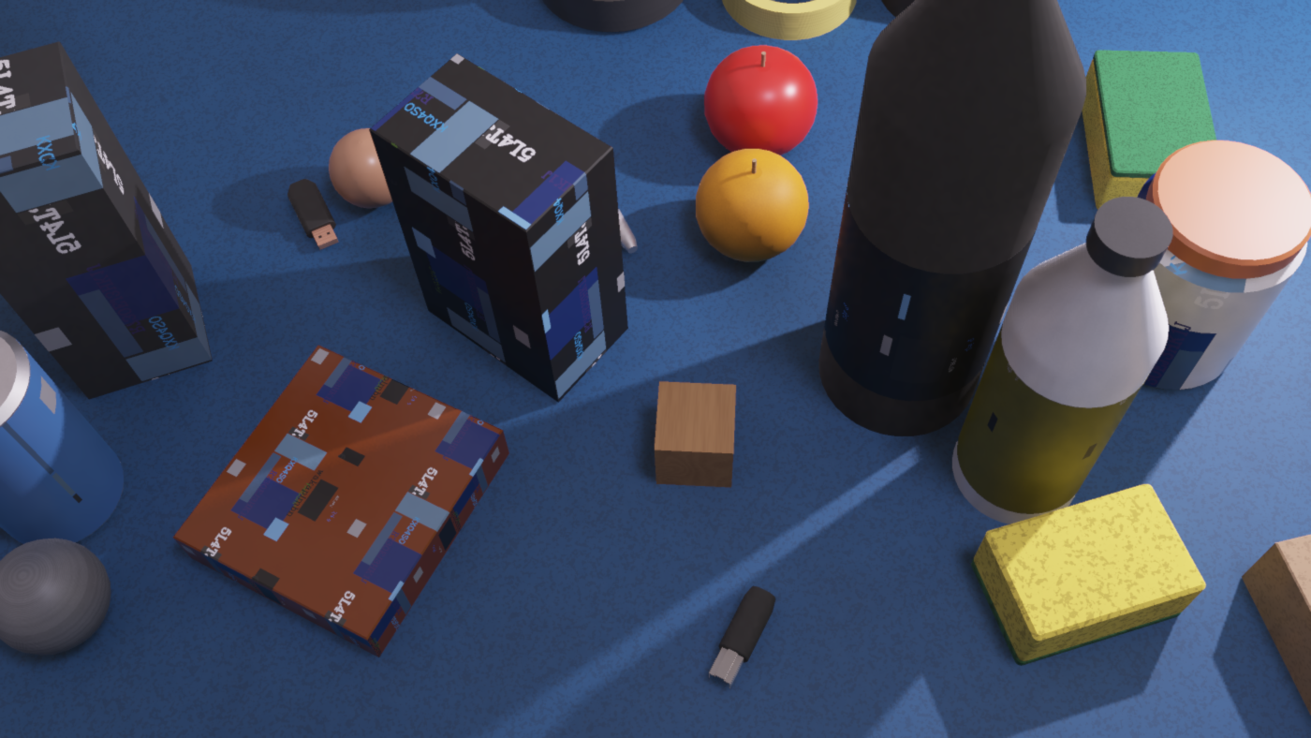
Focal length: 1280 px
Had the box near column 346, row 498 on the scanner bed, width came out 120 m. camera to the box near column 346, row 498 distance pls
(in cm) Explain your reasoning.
120 m can't be right, so I'll go by the picture.
Real span ≈ 12.2 cm
Edges: (252, 433), (443, 555)
Span in the image = √((443 - 252)² + (555 - 433)²) = 227 px
Depth = focal length · real span / span in the image = 1280 · 12.2 / 227 = 68.8 cm
